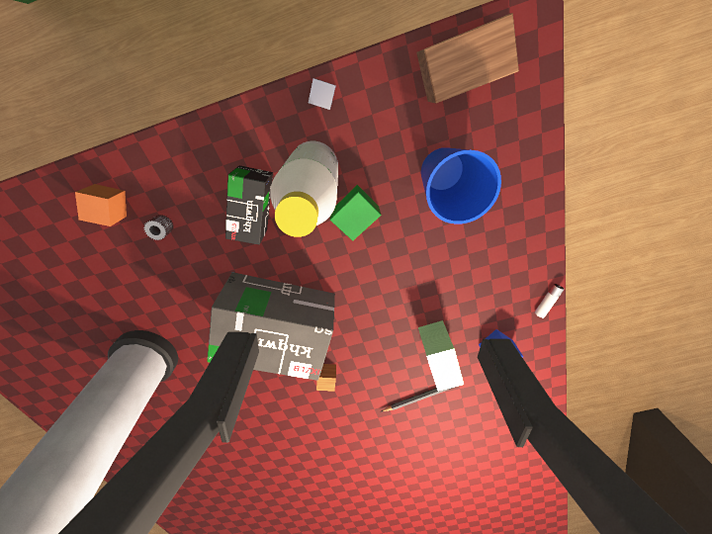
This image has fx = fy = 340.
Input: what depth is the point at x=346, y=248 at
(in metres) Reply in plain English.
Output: Around 0.431 m.
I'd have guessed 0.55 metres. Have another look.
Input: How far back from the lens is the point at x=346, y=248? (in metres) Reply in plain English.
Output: Around 0.431 m.
